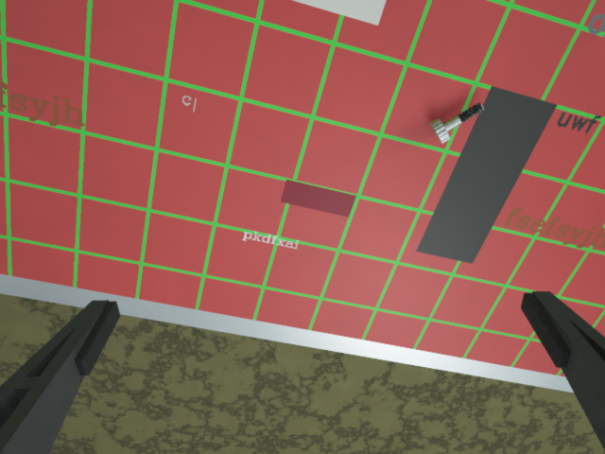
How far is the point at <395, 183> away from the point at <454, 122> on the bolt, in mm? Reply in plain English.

Around 43 millimetres, point to point.

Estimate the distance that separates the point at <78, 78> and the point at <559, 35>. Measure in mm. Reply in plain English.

roughly 220 millimetres

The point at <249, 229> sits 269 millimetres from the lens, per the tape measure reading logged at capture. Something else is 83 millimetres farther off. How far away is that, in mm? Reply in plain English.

That comes to 352 millimetres.

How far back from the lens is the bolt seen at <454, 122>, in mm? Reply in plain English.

234 millimetres from the camera.

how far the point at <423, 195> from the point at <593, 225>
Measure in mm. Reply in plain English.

It comes to 101 millimetres.

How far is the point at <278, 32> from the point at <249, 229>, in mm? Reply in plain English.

It comes to 103 millimetres.

